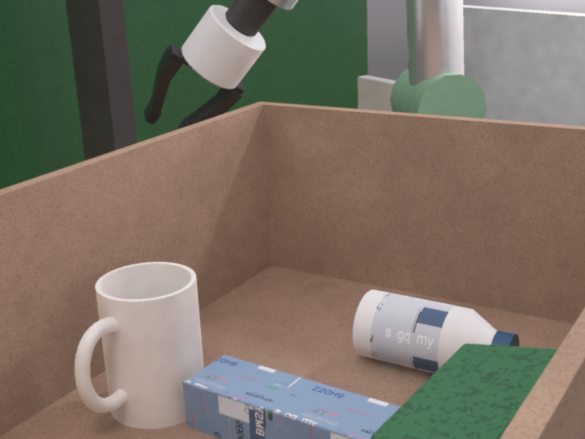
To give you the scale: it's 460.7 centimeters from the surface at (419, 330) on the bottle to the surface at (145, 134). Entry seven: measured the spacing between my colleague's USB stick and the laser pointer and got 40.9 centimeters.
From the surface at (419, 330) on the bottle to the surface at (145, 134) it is 460.7 centimeters.
